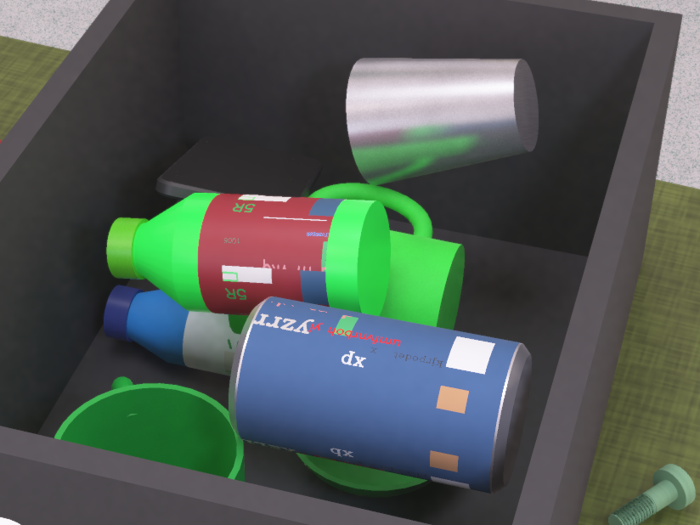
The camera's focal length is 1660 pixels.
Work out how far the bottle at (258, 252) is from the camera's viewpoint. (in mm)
Around 771mm

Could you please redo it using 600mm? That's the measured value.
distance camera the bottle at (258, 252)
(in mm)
600mm

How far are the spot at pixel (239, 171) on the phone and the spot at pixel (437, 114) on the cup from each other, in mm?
Around 90mm

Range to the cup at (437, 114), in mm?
Around 663mm

